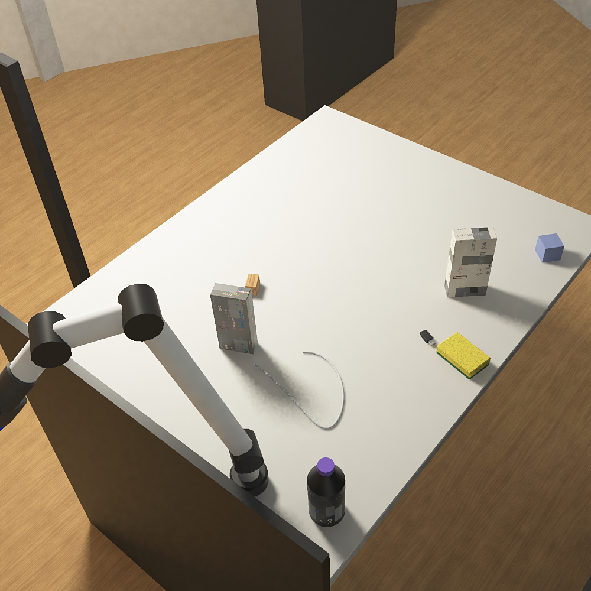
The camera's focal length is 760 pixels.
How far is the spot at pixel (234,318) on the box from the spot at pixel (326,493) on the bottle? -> I'd say 460 mm.
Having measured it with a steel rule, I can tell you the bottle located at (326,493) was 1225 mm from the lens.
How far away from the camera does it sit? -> Based on your figure, 1225 mm.
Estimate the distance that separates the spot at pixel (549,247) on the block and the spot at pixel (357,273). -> I get 427 mm.
